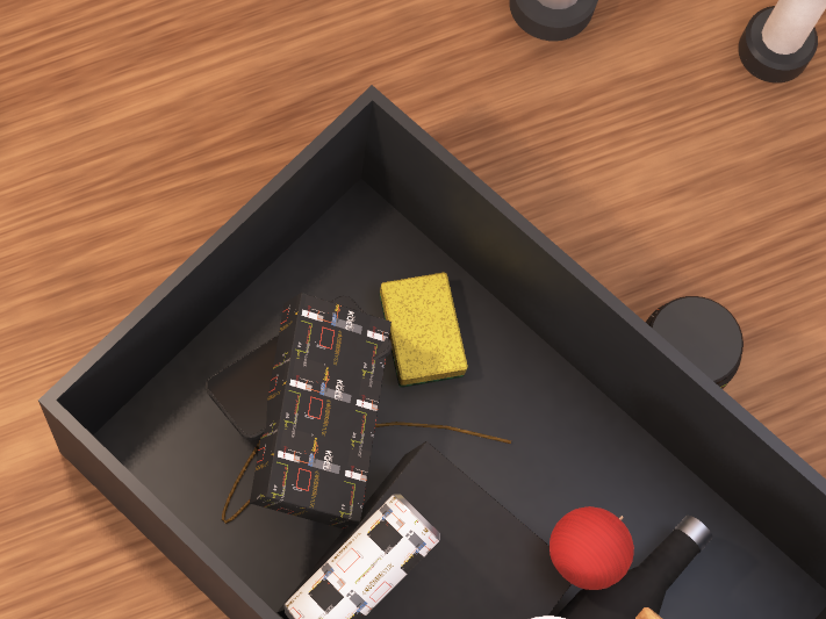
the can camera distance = 4.5 feet
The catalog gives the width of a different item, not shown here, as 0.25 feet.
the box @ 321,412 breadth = 0.3 feet
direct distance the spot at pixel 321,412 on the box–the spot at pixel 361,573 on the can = 0.5 feet
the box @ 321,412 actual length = 0.6 feet
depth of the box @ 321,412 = 4.8 feet
